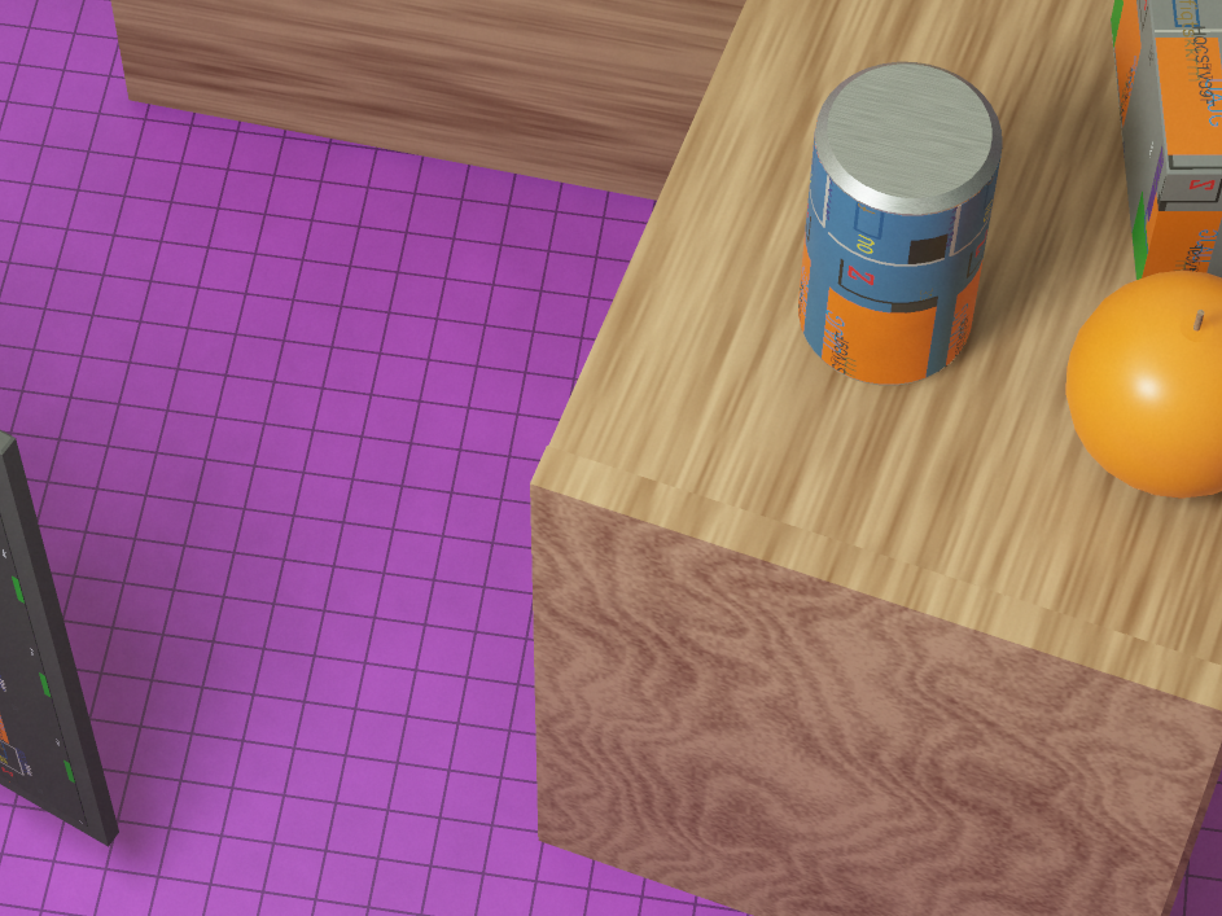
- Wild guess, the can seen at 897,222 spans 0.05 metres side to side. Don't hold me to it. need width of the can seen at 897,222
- 0.06 metres
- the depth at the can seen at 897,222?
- 1.25 metres
